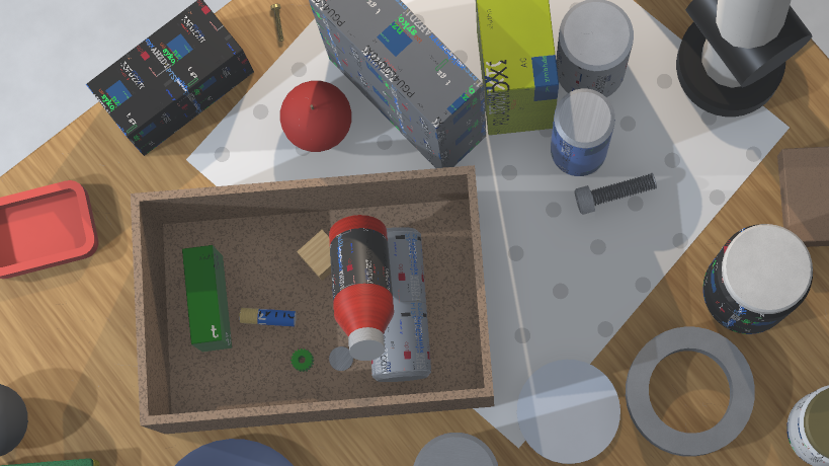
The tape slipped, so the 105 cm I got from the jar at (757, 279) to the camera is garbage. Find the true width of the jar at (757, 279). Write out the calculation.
Distance from the camera: about 158.2 cm
Edge pixels: (723, 245), (791, 312)
Span in pixels = sqrt((791 - 723)^2 + (312 - 245)^2) = 95 px
Focal length: about 1870 px
Real span = distance from the camera * span in pixels / focal length = 158.2 * 95 / 1870 = 8.0 cm
